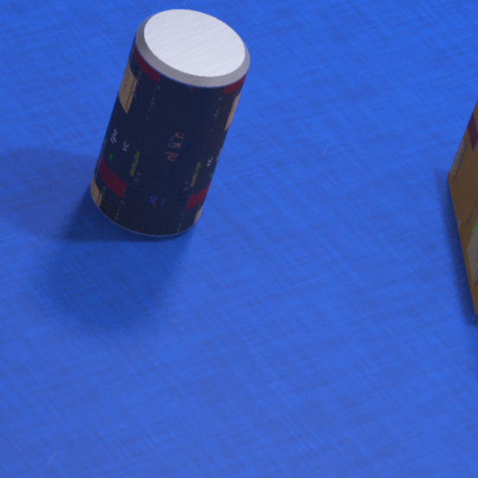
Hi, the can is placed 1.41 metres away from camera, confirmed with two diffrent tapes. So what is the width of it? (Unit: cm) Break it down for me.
Depth = 141.0 cm, as given
Edges: (113, 106), (224, 140)
Size in the image = √((224 − 113)² + (140 − 106)²) = 116 px
Focal length ≈ 3190 px
Real size = depth × size in the image ÷ focal length = 141.0 × 116 ÷ 3190 = 5.1 cm
